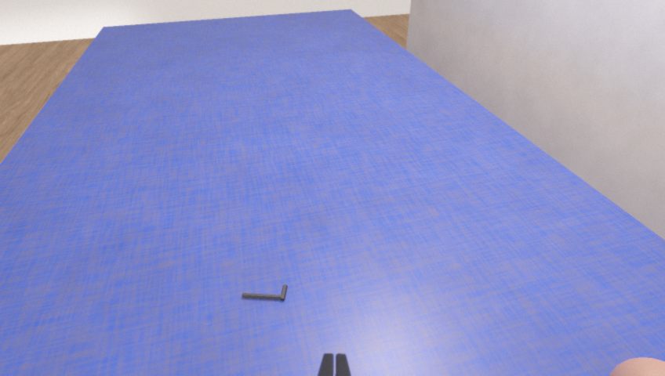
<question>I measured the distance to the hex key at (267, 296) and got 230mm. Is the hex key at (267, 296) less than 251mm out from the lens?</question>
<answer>yes</answer>
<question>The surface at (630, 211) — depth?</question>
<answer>approx. 443mm</answer>
